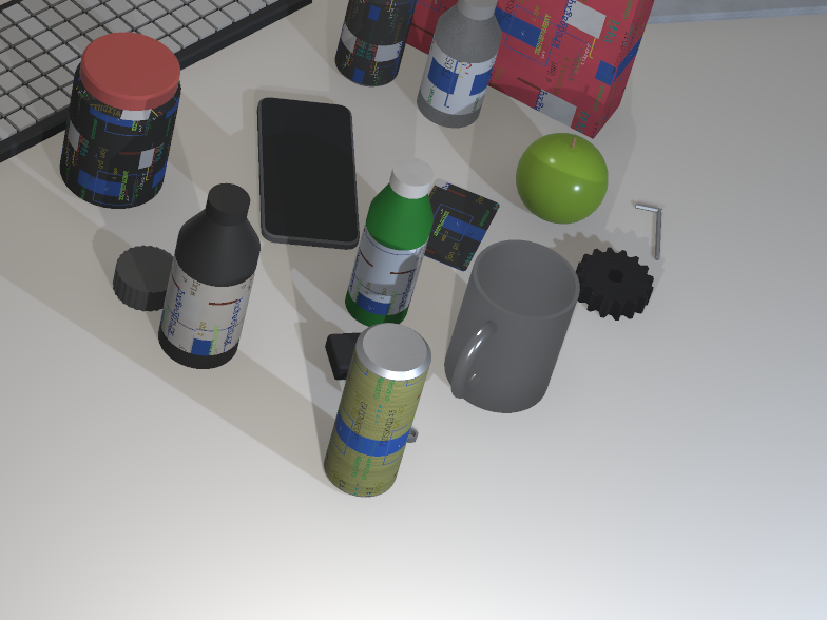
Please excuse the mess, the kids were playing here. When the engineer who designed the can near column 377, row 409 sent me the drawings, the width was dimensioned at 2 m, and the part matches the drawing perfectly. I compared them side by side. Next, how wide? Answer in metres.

That 2 m doesn't fit this picture. I'd estimate 0.05 m.

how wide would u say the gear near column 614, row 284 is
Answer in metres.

about 0.06 m

